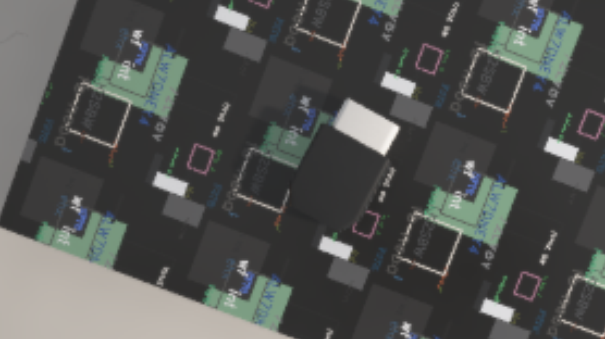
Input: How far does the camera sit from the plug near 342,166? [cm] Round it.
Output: 24 cm
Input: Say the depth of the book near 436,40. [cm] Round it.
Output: 24 cm
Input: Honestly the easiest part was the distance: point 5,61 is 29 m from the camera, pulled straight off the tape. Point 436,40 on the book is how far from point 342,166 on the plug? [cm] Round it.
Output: 5 cm
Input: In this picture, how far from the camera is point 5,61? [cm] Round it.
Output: About 29 cm, going by the photo. Is 29 m a typo?
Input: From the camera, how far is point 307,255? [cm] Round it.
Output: 25 cm
